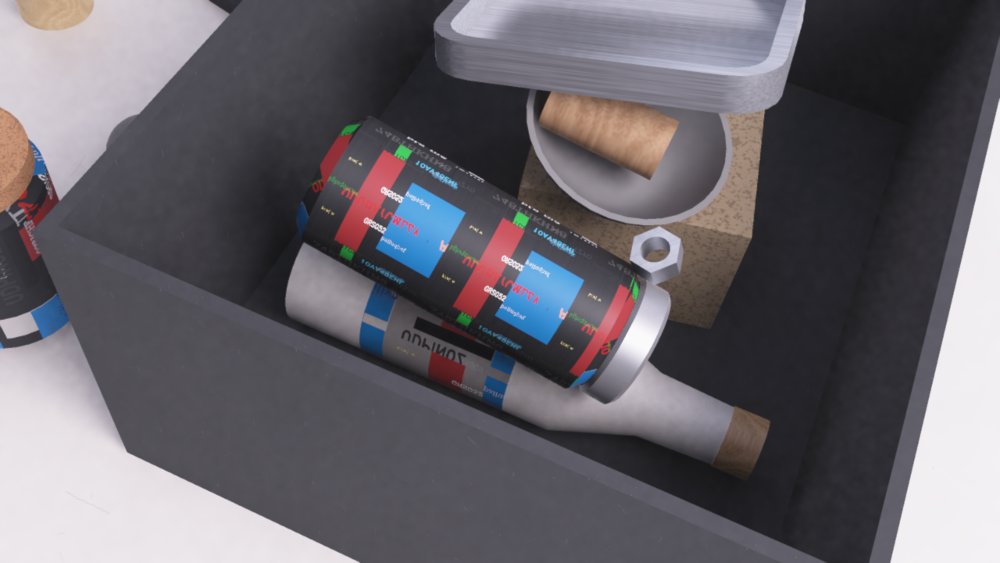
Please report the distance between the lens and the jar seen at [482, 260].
roughly 432 mm
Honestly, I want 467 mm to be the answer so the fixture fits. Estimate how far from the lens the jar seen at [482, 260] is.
roughly 432 mm
